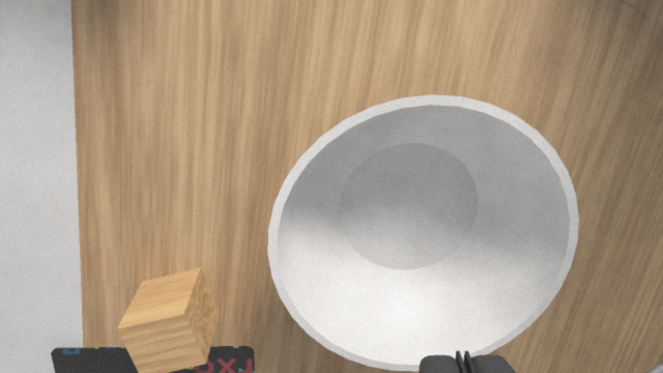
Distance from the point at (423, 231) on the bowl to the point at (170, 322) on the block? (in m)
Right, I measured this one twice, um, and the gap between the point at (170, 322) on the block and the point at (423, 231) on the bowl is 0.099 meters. 0.099 meters
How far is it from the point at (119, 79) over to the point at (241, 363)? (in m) 0.128 meters
